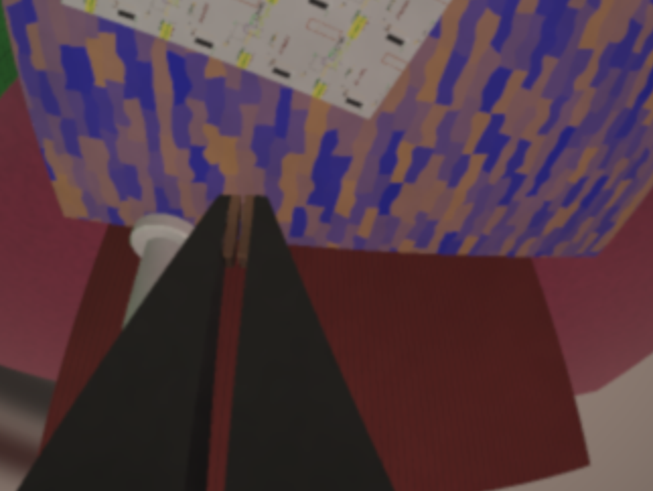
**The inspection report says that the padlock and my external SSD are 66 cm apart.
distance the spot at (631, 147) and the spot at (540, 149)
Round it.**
14 cm.

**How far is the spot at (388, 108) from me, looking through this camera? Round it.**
38 cm.

